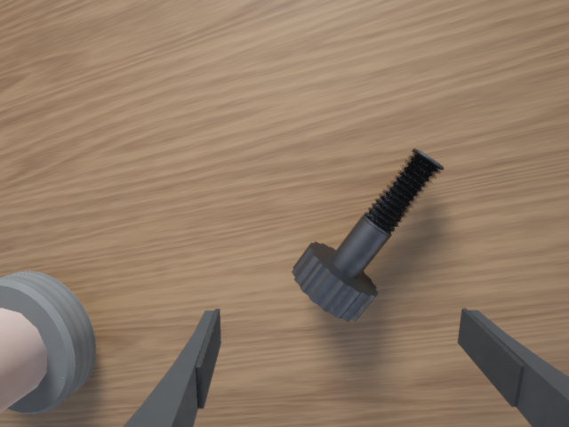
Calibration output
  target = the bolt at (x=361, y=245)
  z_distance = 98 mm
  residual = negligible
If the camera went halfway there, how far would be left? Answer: 49 mm
